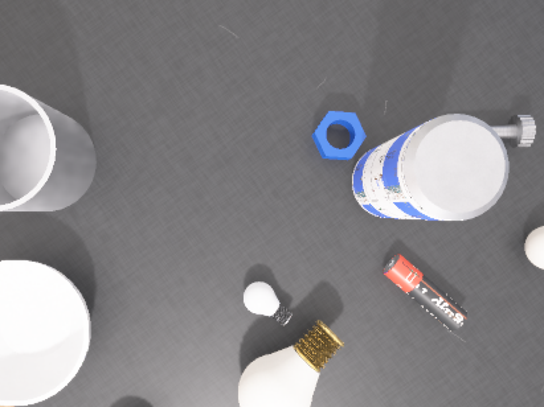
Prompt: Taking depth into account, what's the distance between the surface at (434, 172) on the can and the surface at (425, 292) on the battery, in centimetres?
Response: 14.3 centimeters.

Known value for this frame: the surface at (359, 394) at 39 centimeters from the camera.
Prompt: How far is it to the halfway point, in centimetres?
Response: 19.5 centimeters.

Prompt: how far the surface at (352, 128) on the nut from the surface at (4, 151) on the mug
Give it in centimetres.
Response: 25.2 centimeters.

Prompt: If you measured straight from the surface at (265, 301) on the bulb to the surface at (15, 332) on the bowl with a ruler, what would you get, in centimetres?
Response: 18.3 centimeters.

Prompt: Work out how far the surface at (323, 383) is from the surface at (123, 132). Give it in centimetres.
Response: 23.9 centimeters.

